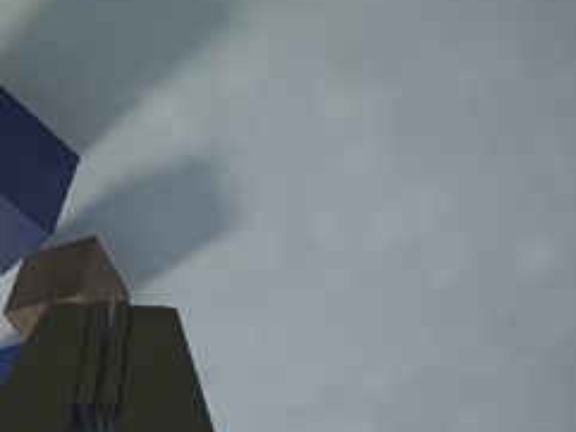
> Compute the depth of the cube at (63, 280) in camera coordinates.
about 17.5 cm
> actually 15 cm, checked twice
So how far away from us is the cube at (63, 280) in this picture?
15 cm
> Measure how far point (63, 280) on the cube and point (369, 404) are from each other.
about 14.1 cm
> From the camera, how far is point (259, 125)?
about 15 cm
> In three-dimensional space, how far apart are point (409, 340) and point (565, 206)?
about 7.5 cm
